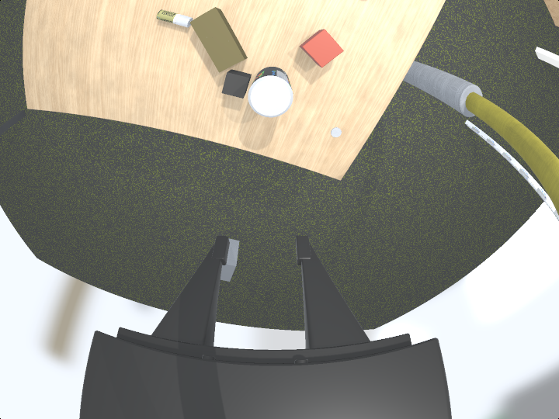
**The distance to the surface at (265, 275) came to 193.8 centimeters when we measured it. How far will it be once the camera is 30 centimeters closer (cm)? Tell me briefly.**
It works out to 163.8 centimeters.

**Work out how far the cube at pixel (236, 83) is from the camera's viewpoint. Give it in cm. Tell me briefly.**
Relative to the camera, the cube at pixel (236, 83) sits at a depth of 26.8 centimeters.

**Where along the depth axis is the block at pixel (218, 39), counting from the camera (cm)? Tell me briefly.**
The block at pixel (218, 39) sits 22 centimeters from the camera.

